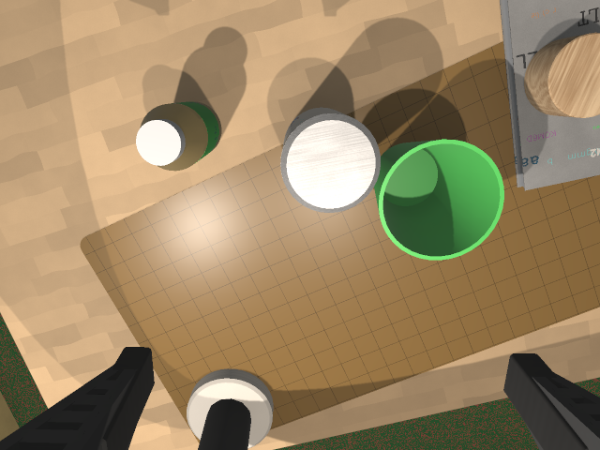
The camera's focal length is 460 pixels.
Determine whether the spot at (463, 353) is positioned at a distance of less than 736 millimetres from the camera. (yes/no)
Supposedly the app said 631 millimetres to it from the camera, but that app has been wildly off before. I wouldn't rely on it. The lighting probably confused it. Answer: yes
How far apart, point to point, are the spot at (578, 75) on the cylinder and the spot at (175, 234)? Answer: 360 millimetres
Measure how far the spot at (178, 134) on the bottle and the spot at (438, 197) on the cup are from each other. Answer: 235 millimetres
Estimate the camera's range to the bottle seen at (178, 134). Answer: 301 millimetres
